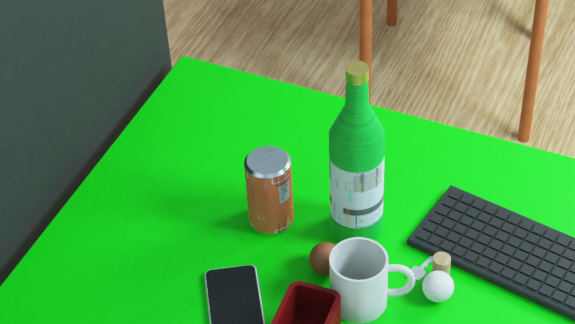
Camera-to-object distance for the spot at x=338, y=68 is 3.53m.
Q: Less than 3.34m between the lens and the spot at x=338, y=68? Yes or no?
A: no
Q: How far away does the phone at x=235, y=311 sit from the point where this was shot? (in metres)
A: 1.89
